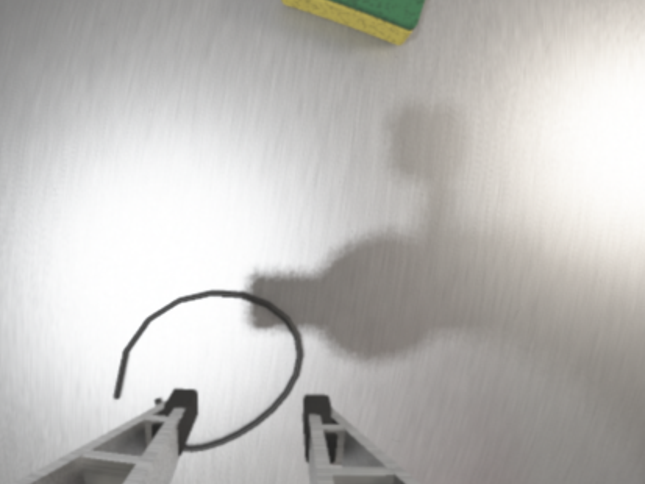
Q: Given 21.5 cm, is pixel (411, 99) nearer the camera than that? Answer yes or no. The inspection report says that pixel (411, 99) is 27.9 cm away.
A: no
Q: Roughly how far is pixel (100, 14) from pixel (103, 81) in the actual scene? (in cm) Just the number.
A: 4.9
